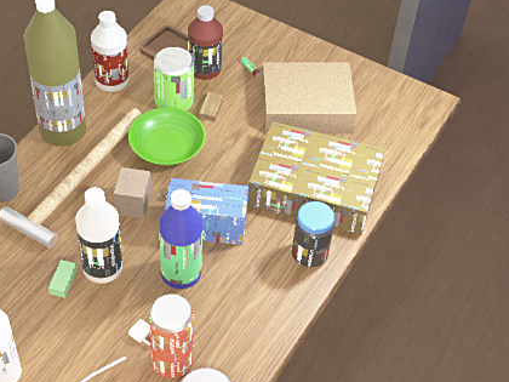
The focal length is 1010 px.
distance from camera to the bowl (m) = 1.88
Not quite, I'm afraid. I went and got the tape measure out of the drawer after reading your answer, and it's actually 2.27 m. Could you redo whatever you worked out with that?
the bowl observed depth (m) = 2.27
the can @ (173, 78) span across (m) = 0.09
